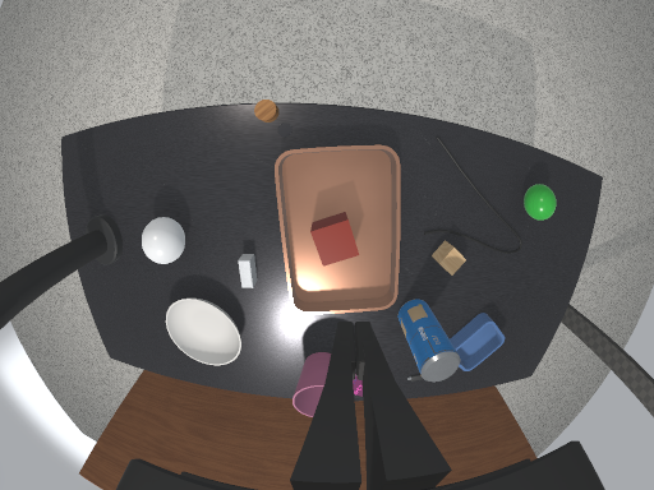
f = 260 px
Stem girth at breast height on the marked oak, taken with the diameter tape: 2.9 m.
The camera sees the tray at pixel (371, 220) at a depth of 0.35 m.
